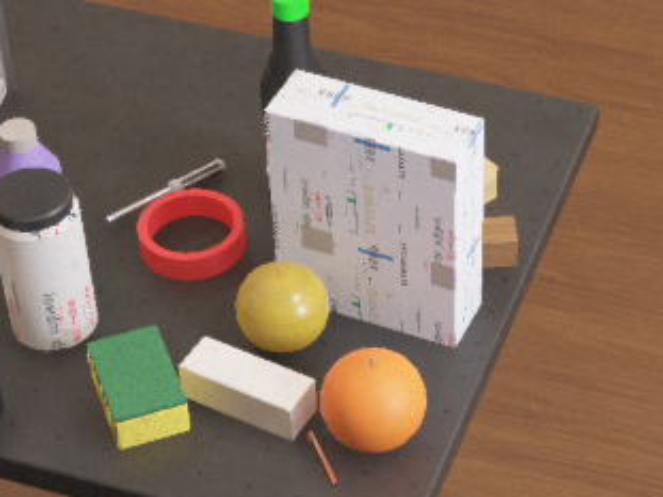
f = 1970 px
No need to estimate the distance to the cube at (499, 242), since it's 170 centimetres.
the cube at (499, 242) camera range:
170 centimetres
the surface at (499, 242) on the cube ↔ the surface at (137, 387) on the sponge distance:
34 centimetres
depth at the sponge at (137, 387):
158 centimetres
